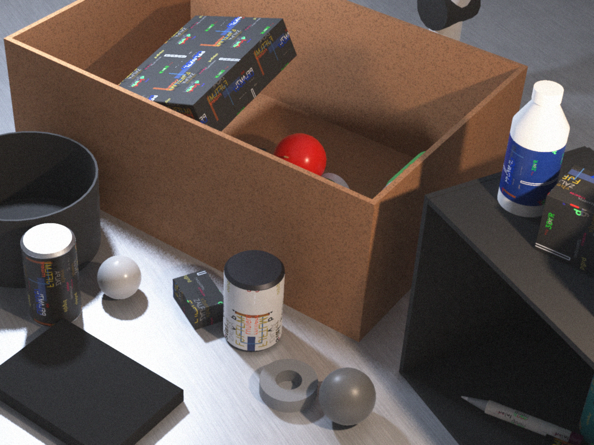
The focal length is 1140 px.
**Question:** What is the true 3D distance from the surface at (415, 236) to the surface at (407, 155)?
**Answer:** about 0.33 meters

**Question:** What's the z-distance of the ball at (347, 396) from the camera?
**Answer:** about 1.29 meters

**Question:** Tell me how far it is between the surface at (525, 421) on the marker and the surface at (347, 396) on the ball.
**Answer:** about 0.21 meters

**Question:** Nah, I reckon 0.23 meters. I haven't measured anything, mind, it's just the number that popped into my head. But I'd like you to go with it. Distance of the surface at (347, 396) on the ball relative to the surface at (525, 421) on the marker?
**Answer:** about 0.21 meters

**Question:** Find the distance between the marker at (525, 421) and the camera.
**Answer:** about 1.33 meters

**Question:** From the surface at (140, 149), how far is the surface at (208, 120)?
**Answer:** about 0.1 meters

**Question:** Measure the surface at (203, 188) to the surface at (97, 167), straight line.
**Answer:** about 0.15 meters

